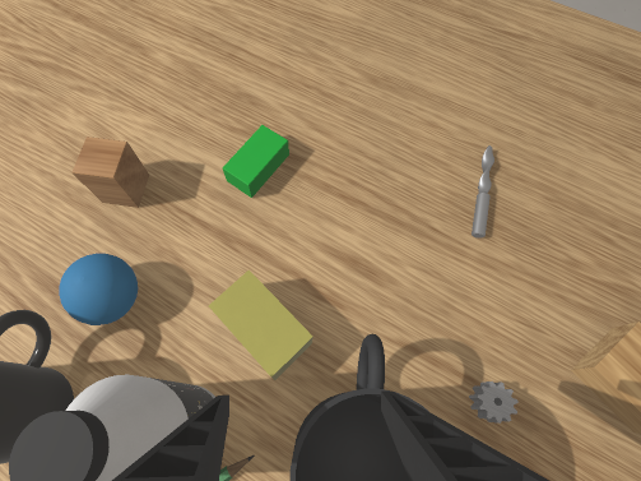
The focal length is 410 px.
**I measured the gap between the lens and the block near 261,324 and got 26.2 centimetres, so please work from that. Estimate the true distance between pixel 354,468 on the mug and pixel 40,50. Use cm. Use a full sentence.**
A string stretched from pixel 354,468 on the mug to pixel 40,50 would measure 47.1 centimetres.

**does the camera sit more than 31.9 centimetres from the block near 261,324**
no

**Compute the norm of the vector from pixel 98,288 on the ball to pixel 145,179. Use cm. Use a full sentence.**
A string stretched from pixel 98,288 on the ball to pixel 145,179 would measure 11.6 centimetres.

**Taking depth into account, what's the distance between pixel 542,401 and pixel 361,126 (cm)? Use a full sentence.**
The vector from pixel 542,401 to pixel 361,126 has a length of 25.2 centimetres.

